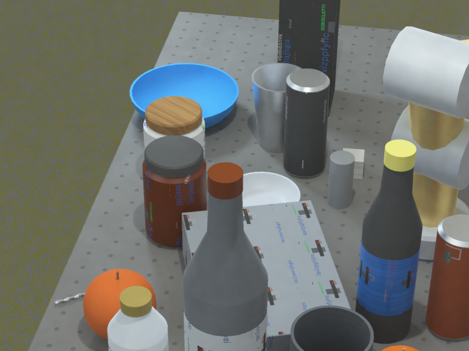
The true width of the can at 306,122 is 5.2 cm.
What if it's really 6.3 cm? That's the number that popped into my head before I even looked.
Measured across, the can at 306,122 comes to 5.2 cm.
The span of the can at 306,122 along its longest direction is 14 cm.
